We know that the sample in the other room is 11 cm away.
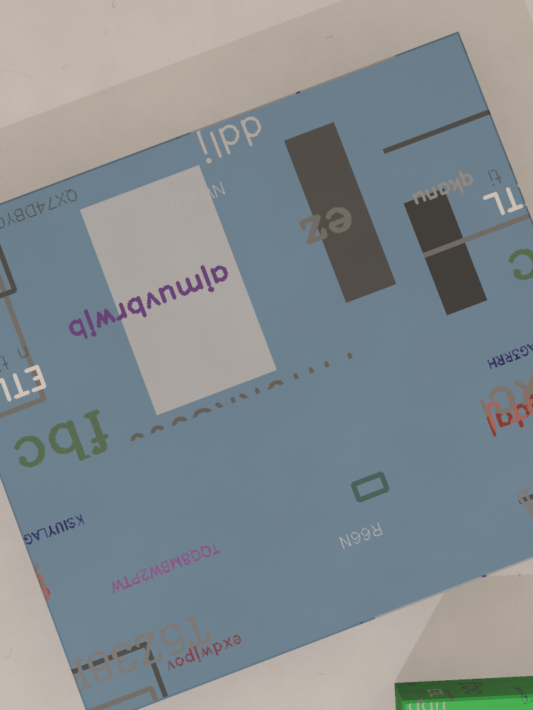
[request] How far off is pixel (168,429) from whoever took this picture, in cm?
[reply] 40.4 cm
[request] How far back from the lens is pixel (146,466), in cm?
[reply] 40.3 cm
